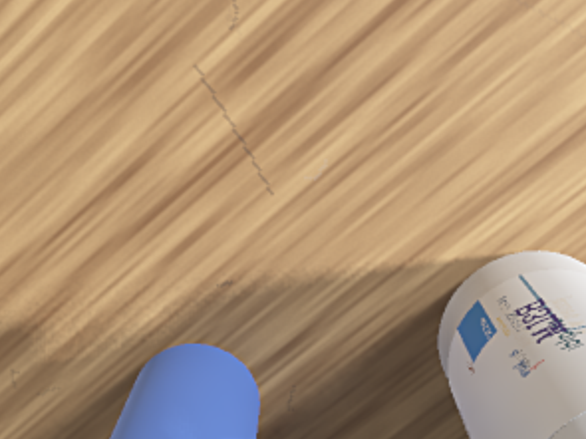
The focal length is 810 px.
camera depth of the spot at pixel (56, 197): 19.5cm.
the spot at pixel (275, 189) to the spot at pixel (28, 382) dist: 8.2cm.
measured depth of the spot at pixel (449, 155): 19.2cm.
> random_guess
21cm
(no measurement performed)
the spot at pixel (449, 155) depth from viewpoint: 19.2cm.
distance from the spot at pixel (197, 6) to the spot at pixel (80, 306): 7.8cm.
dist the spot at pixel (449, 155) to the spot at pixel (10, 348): 11.9cm.
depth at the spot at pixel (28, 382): 20.7cm.
